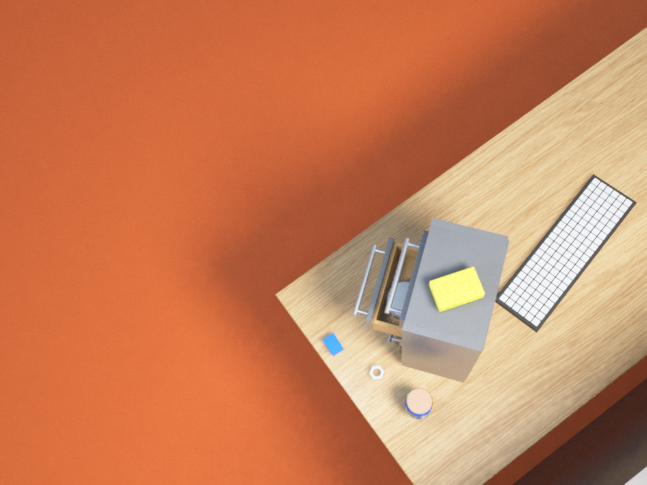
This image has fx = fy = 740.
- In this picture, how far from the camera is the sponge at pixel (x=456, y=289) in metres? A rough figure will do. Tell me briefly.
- 1.4 m from the camera.
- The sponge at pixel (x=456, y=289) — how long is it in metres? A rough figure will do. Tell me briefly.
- I'd put the sponge at pixel (x=456, y=289) at 0.1 m.
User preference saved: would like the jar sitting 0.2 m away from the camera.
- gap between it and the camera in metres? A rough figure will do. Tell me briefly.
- 1.7 m from the camera.
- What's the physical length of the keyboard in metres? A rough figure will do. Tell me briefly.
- close to 0.4 m
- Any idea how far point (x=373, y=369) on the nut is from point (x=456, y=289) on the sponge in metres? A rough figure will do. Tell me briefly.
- Just about 0.5 m.
